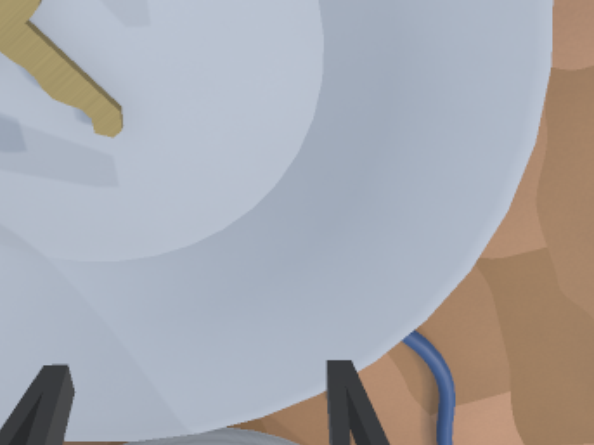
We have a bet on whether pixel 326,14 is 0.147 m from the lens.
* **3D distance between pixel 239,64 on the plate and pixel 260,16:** 0.01 m.
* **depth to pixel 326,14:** 0.152 m.
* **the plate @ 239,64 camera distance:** 0.158 m.
